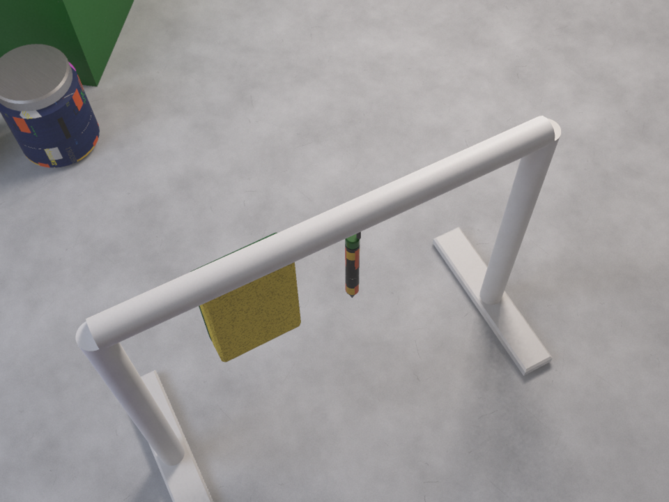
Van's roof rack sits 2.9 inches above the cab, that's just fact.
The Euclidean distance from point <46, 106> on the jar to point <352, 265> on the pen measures 16 inches.
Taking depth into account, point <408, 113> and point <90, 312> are 16 inches apart.
